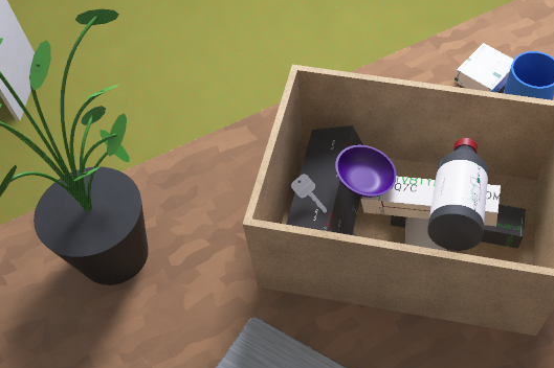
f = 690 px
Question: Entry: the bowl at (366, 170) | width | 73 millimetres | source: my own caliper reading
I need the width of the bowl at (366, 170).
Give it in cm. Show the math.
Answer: True span ≈ 7.3 cm, as given
Answer: 7.3 cm
